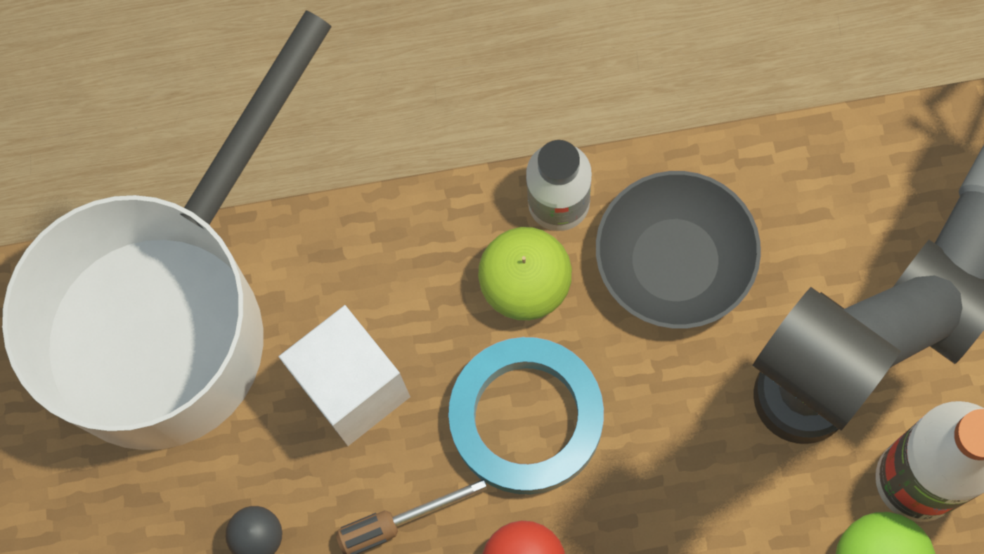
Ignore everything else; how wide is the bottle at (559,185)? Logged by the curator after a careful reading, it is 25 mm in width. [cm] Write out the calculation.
Actual span ≈ 2.5 cm, as given
Answer: 2.5 cm
